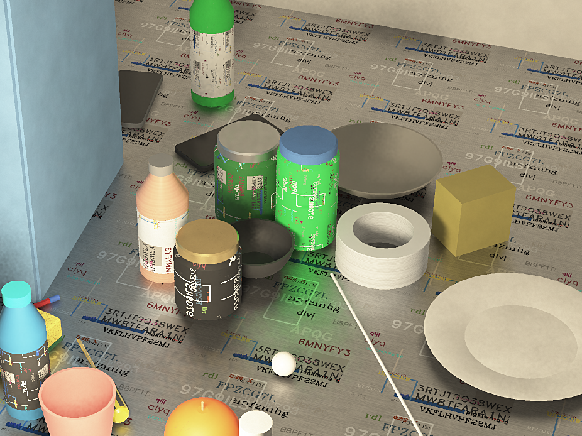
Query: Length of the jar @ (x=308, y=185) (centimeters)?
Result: 16cm.
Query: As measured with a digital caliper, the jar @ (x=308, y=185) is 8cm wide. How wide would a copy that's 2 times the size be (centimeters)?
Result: 16cm.
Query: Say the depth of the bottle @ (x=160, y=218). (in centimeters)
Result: 176cm.
